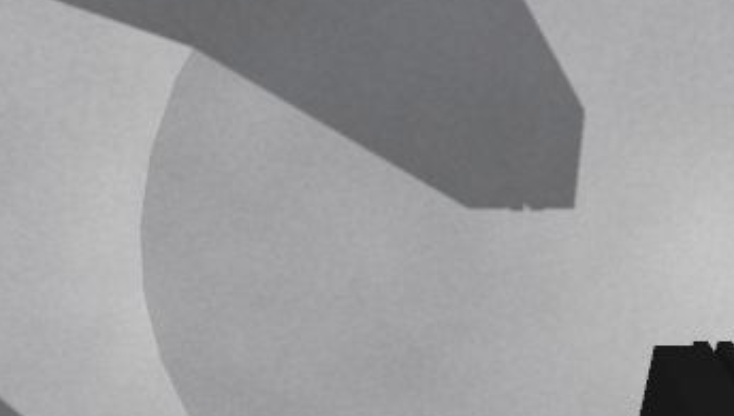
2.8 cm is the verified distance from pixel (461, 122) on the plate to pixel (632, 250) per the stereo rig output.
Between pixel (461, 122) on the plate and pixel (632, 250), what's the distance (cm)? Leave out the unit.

2.8

